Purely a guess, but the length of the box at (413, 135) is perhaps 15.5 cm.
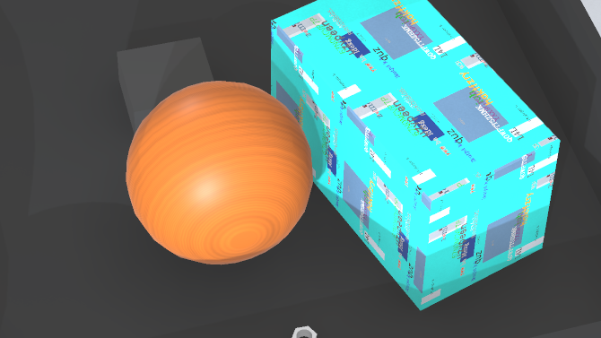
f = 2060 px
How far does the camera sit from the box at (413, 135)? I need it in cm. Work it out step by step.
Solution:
Physical span ≈ 14.7 cm
Edges: (307, 5), (518, 259)
Apparent span = sqrt((518 - 307)^2 + (259 - 5)^2) = 330 px
Distance = focal length * physical span / apparent span = 2060 * 14.7 / 330 = 91.8 cm
